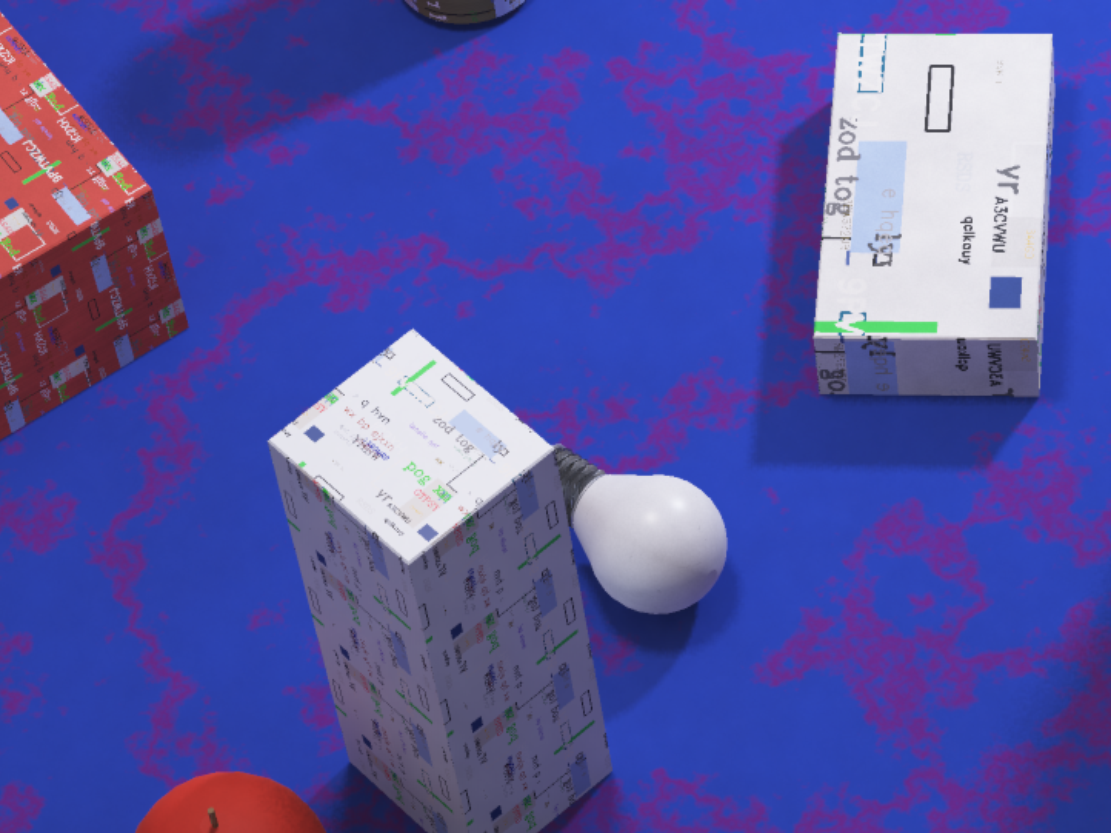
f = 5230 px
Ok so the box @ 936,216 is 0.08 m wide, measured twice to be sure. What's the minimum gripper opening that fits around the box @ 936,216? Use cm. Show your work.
True size = 8.0 cm (your figure)
There's nothing to calculate: the width is 8.0 cm.
